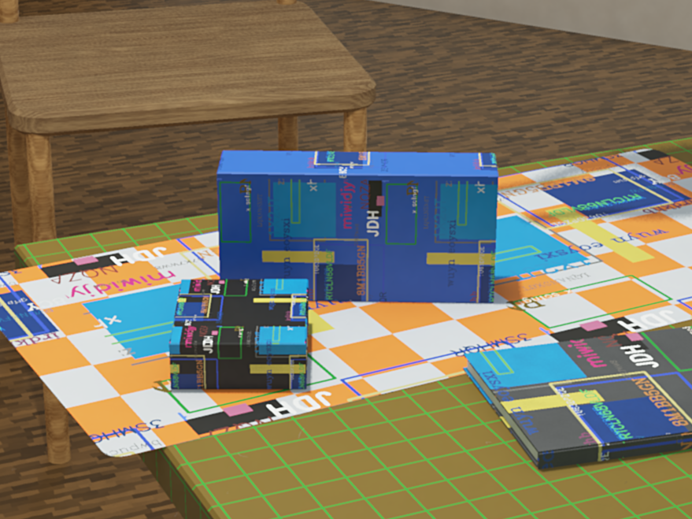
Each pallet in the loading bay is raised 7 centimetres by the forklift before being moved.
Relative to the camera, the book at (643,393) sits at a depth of 101.6 centimetres.
